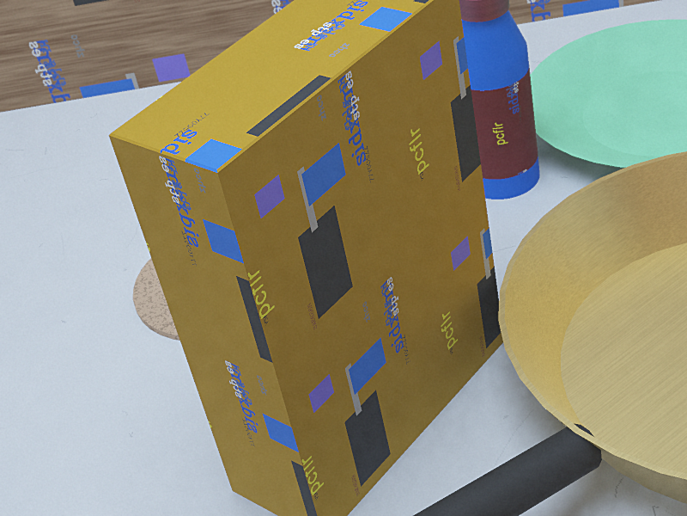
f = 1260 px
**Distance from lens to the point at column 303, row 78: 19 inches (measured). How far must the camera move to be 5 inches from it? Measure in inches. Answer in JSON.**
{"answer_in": 14}

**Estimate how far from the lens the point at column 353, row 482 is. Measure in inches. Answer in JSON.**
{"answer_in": 22.6}

